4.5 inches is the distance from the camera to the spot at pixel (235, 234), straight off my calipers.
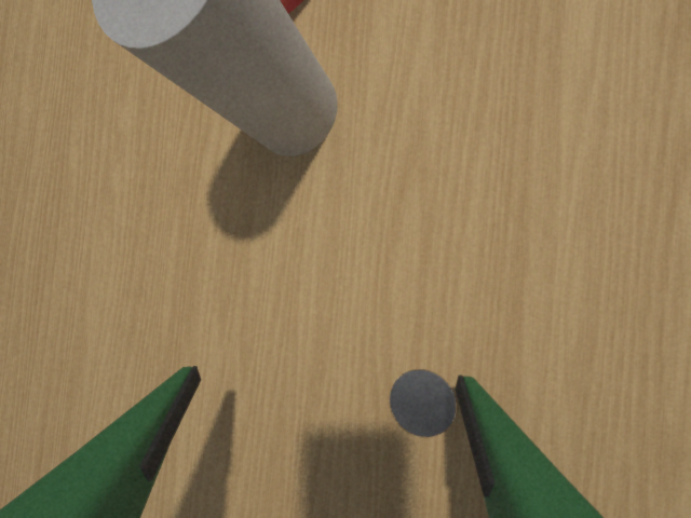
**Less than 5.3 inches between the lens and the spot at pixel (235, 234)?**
yes

